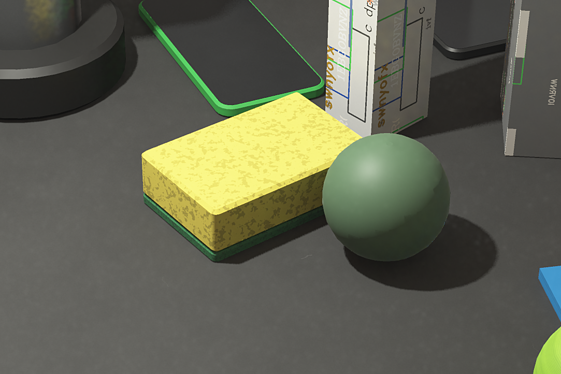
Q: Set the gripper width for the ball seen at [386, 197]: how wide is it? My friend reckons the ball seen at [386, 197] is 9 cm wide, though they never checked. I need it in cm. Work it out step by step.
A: Depth ~ 82.2 cm
Endpoints: (323, 191), (449, 202)
Apparent span = sqrt((449 - 323)**2 + (202 - 191)**2) = 126 px
Focal length ~ 1600 px
True span = depth * apparent span / focal length = 82.2 * 126 / 1600 = 6.5 cm
